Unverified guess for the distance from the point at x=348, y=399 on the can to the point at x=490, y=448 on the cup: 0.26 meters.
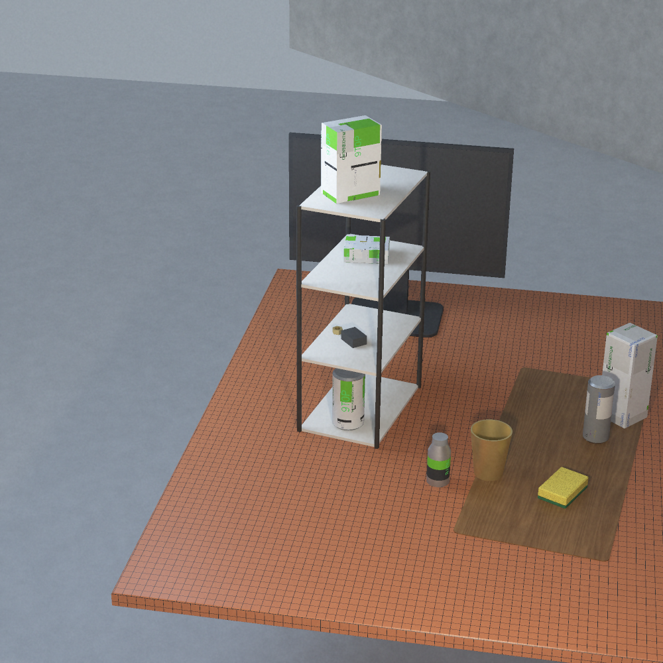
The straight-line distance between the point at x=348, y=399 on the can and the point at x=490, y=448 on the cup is 0.32 meters.
